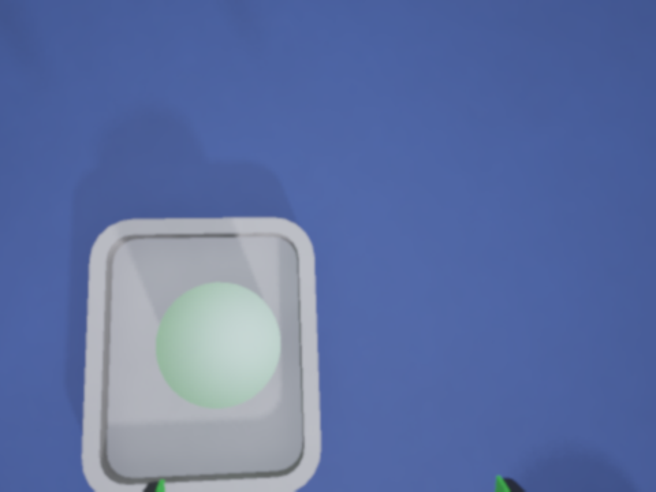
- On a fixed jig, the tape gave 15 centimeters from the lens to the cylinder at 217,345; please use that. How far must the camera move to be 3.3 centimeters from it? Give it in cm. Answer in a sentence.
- That comes to 11.7 centimeters.
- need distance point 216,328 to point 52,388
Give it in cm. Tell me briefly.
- Straight line: 6.9 centimeters.
